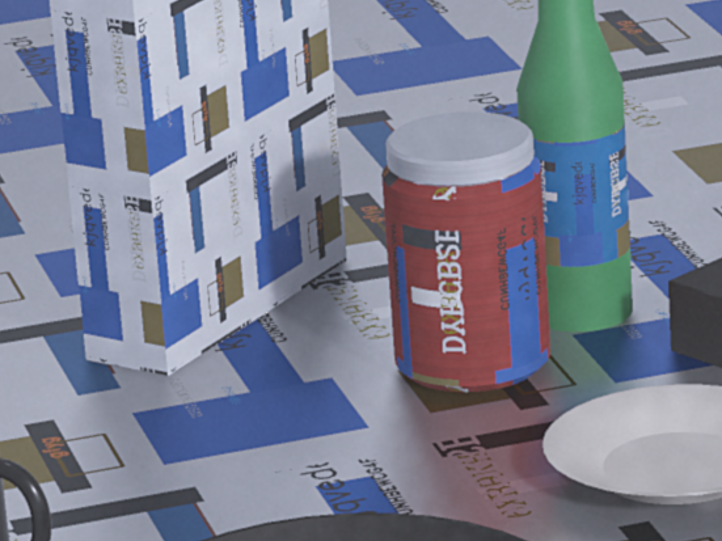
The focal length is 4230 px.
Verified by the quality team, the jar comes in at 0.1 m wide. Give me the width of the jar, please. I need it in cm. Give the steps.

Actual span = 10.0 cm, as given
No estimate is needed, so the answer is 10.0 cm.
